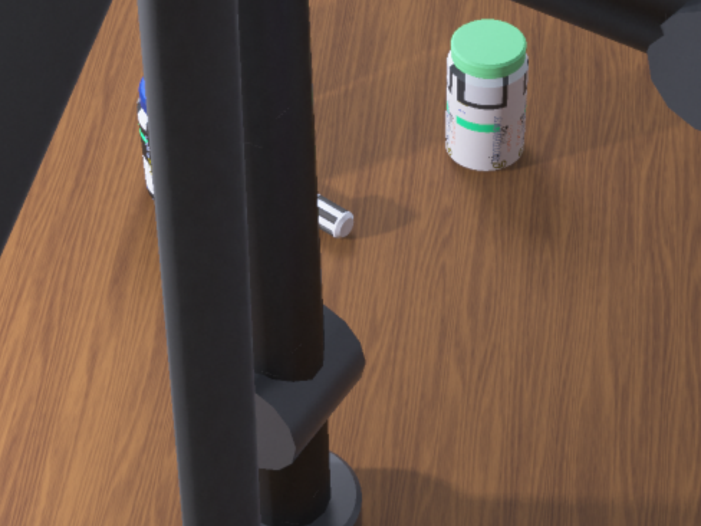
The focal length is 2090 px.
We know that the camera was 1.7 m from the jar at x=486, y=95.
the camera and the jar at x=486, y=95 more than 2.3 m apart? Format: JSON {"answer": false}
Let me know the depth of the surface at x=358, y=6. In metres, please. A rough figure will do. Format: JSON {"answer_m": 1.9}
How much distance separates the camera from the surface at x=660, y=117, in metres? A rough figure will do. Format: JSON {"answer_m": 1.8}
